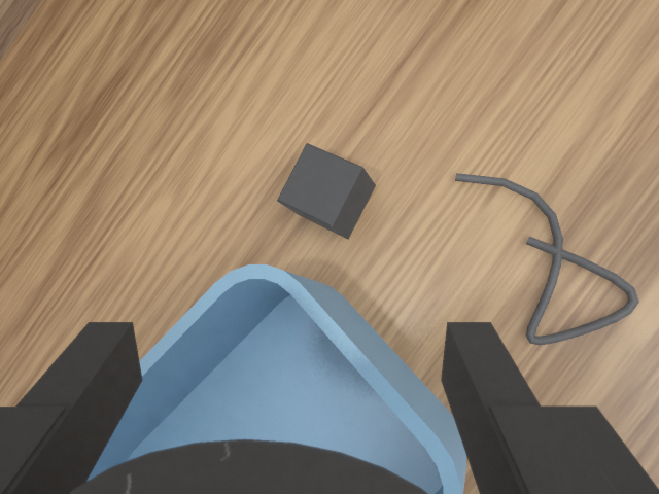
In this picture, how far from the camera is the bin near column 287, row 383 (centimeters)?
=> 30.6
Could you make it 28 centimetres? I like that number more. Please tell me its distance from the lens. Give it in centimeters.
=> 30.6
